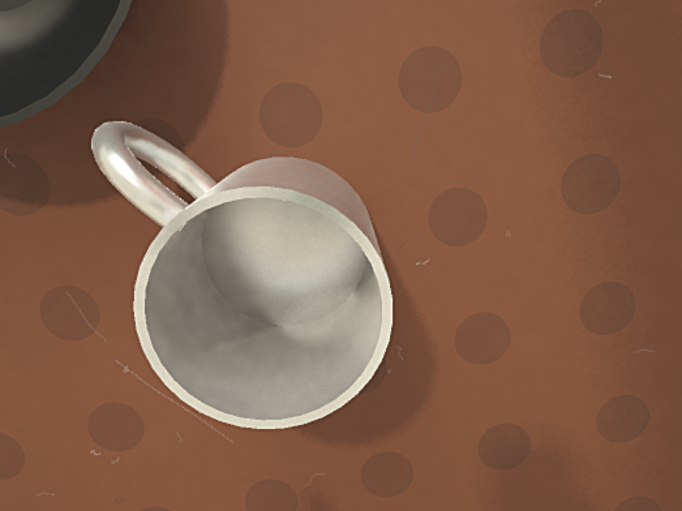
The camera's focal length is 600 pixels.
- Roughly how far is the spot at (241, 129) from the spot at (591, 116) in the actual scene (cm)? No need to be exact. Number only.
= 14
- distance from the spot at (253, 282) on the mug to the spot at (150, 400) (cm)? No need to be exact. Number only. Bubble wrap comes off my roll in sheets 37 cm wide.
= 7
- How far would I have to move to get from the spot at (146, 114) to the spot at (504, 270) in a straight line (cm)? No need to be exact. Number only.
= 16
